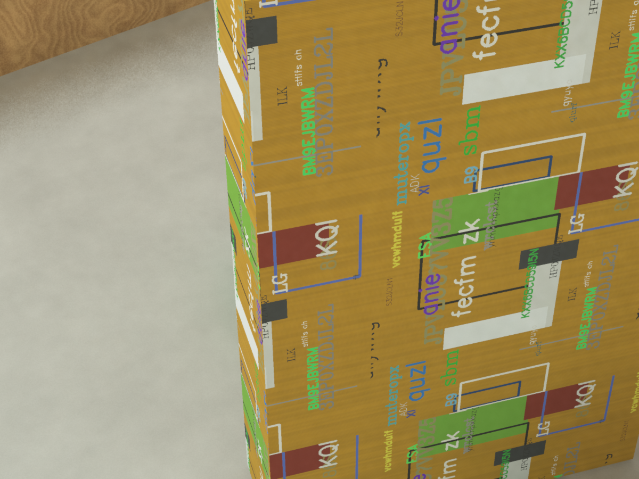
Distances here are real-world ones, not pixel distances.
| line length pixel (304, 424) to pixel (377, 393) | 1.4 inches. |
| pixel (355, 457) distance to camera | 23.1 inches. |
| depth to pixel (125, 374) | 27.8 inches. |
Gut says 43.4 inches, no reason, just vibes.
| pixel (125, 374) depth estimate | 27.8 inches. |
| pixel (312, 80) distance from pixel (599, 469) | 12.3 inches. |
